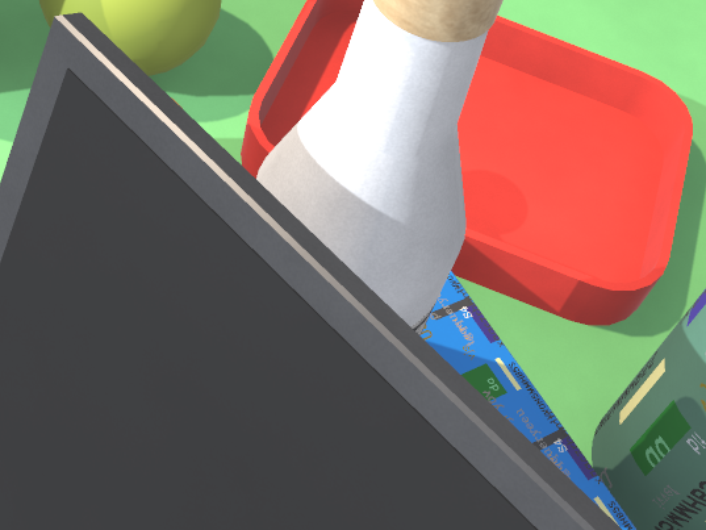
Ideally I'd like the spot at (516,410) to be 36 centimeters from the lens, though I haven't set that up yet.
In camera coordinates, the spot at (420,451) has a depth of 23.7 centimeters.
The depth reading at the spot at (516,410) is 40.6 centimeters.
